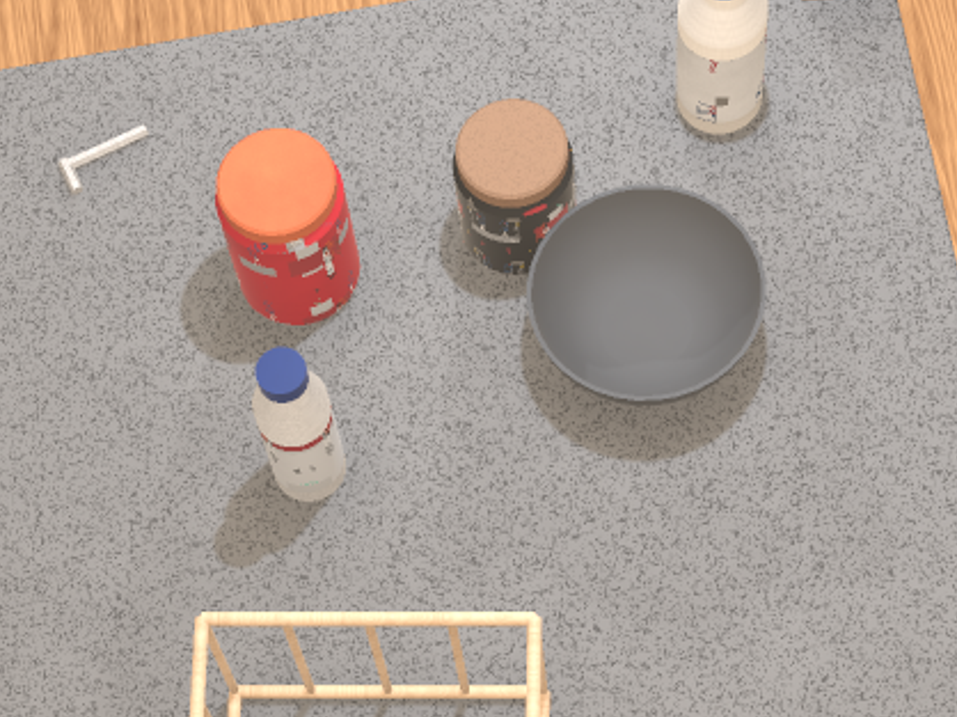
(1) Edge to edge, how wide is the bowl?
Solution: My estimate is 15 cm.
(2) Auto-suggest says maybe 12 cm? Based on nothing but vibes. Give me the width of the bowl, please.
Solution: Maybe 15 cm.
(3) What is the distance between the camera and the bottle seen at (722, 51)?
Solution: It's about 172 cm away.
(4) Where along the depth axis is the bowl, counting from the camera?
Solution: Looks like 178 cm.
